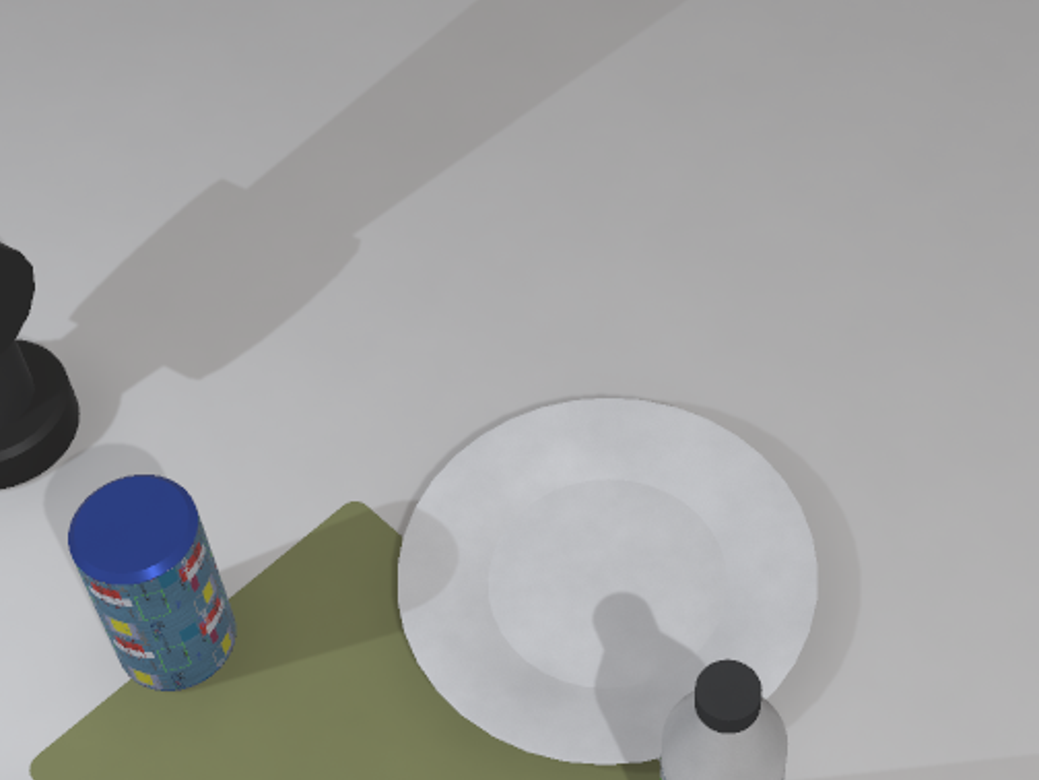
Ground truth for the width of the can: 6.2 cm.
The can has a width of 6.2 cm.
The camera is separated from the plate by 104.9 cm.
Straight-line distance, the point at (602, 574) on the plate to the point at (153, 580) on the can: 25.8 cm.
